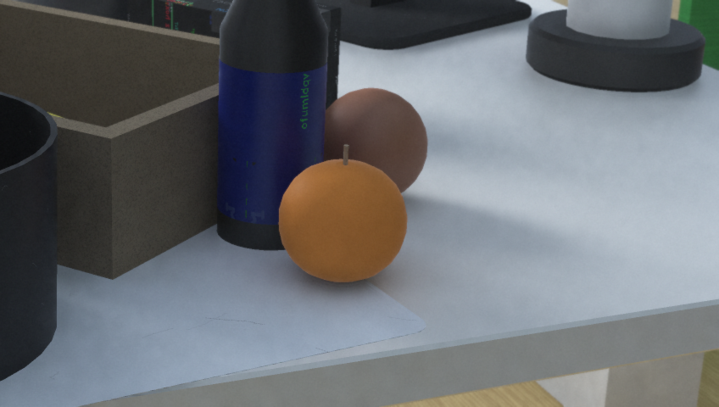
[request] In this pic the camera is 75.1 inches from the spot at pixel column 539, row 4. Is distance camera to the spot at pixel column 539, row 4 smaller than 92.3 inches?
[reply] yes
